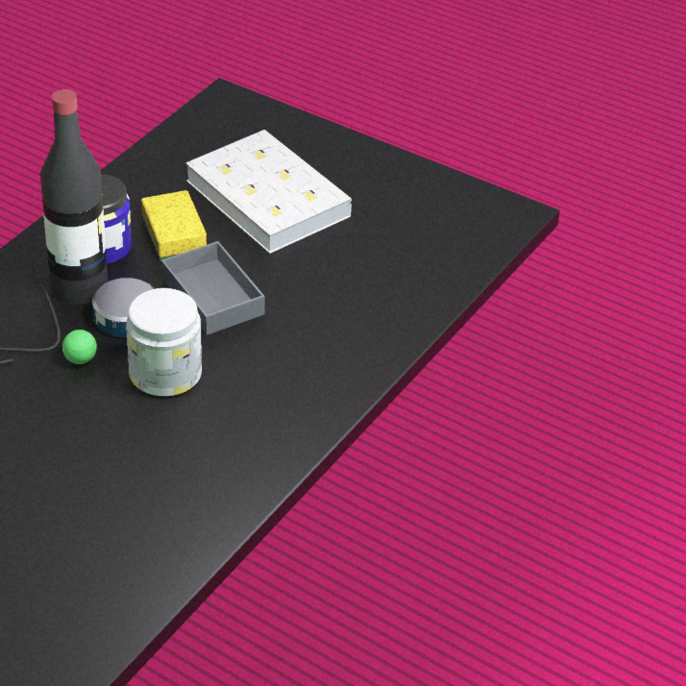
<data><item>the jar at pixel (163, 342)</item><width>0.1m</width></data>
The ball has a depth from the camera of 2.5m.
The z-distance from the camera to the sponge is 2.7m.
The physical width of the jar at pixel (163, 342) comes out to 0.1m.
